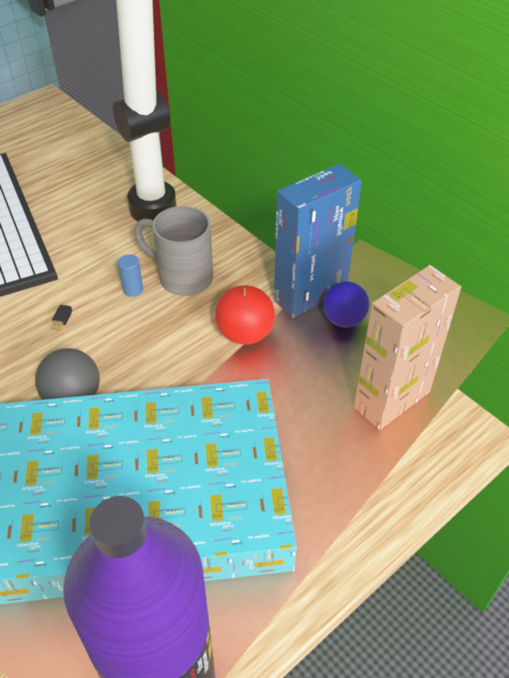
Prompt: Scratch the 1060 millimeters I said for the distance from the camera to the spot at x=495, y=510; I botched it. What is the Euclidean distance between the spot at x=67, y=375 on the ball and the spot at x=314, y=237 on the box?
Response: Taking depth into account, the spot at x=67, y=375 on the ball and the spot at x=314, y=237 on the box are 318 millimeters apart.

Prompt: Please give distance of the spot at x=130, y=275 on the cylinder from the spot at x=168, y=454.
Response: The Euclidean distance from the spot at x=130, y=275 on the cylinder to the spot at x=168, y=454 measures 282 millimeters.

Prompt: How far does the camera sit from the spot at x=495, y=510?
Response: Relative to the camera, the spot at x=495, y=510 sits at a depth of 1380 millimeters.

